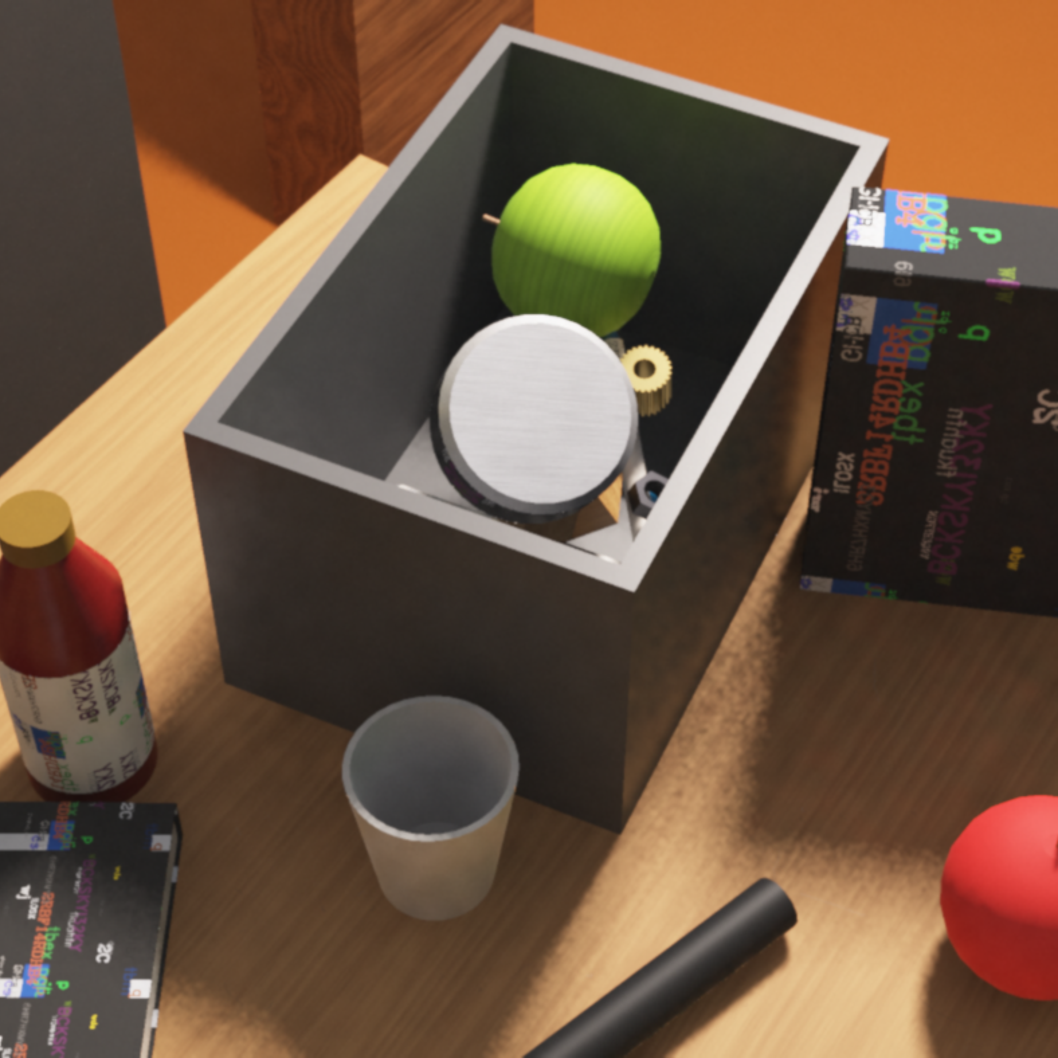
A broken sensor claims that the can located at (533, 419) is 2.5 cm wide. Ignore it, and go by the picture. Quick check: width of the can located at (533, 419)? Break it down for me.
Depth ≈ 95.4 cm
Opposite edges: (459, 492), (606, 346)
Size in pixels = sqrt((606 - 459)^2 + (492 - 346)^2) = 207 px
Focal length ≈ 2280 px
Real size = depth * size in pixels / focal length = 95.4 * 207 / 2280 = 8.7 cm
